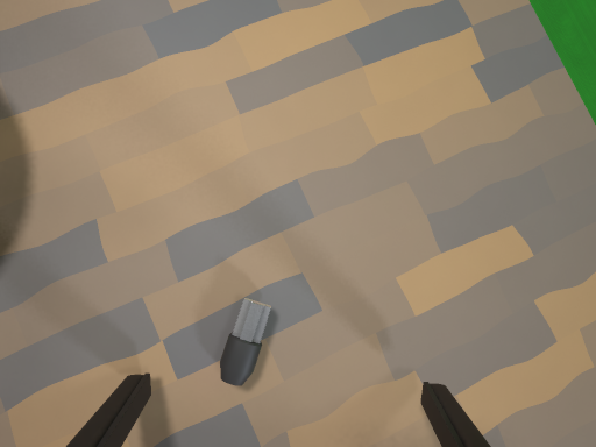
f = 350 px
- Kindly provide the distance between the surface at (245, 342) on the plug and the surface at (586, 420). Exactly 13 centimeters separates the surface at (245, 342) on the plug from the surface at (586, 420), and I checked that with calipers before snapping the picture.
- 13 centimeters
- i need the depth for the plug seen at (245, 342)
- 11.2 centimeters
